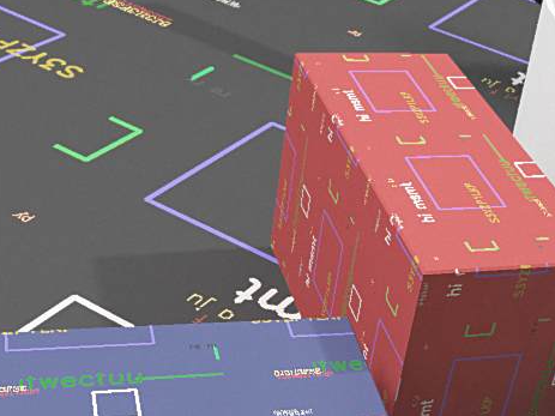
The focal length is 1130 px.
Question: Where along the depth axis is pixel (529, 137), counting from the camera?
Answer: ~22 inches

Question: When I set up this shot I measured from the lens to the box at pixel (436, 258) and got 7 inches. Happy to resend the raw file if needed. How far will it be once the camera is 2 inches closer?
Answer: 5 inches

